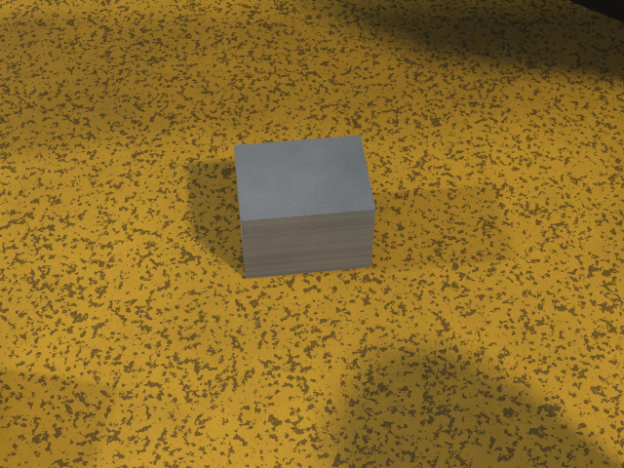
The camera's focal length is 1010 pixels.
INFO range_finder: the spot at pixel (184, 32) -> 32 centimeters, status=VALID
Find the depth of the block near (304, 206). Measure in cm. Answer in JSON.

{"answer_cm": 24.5}

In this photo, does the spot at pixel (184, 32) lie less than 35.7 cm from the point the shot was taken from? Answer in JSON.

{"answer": true}

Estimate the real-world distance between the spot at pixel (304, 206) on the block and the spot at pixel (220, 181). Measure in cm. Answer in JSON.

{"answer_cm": 4.3}

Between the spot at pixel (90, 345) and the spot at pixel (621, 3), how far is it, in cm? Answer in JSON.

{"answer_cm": 19.1}

